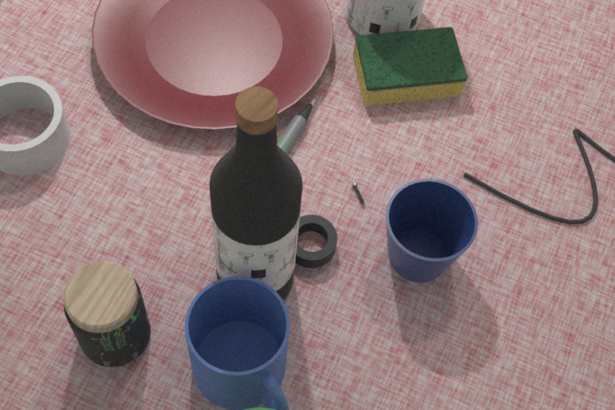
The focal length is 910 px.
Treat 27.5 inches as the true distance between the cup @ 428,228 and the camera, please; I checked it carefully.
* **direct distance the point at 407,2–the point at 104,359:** 14.6 inches.
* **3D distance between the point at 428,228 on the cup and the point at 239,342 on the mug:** 6.7 inches.
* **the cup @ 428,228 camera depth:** 27.5 inches.
